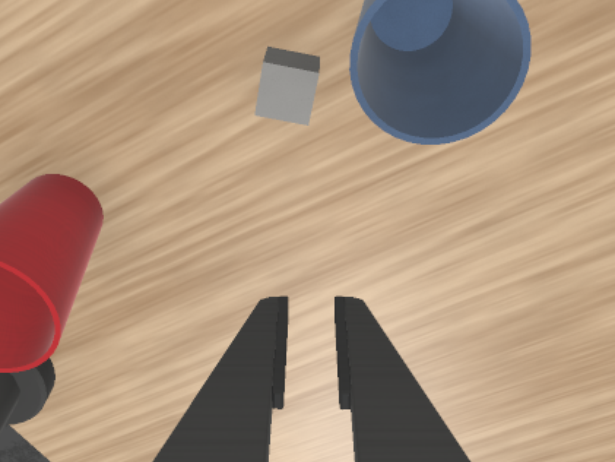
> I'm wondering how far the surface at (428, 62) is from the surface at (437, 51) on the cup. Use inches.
0.3 in
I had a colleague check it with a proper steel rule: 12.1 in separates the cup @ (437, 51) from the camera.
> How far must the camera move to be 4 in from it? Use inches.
8.1 in
